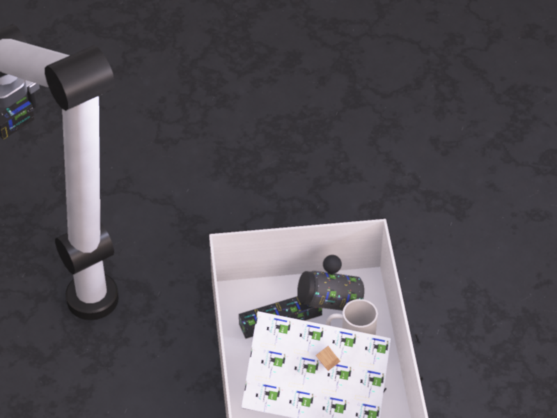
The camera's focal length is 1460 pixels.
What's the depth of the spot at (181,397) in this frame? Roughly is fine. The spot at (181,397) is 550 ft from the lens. About 10 ft, going by the photo. Is 550 ft a typo?
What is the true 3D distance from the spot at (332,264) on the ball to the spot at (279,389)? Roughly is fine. 1 ft
